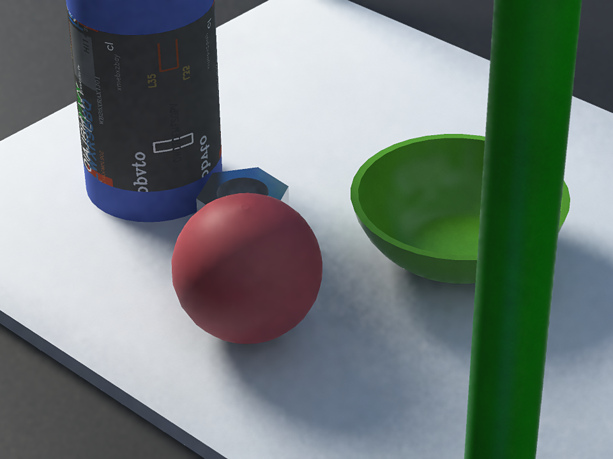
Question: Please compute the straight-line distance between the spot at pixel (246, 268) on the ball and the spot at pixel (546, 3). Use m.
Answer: 0.231 m

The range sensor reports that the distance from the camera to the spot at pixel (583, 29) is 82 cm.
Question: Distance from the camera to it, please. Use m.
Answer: 0.82 m

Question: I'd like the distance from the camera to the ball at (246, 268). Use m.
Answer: 0.583 m

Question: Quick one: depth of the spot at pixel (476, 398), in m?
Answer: 0.447 m

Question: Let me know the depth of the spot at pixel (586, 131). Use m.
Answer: 0.733 m

